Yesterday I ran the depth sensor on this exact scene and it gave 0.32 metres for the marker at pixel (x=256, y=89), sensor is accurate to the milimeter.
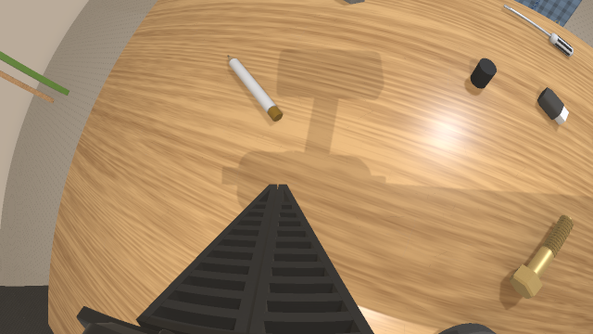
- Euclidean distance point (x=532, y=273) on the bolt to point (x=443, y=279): 0.11 metres
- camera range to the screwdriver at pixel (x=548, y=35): 0.233 metres
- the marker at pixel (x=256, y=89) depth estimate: 0.32 metres
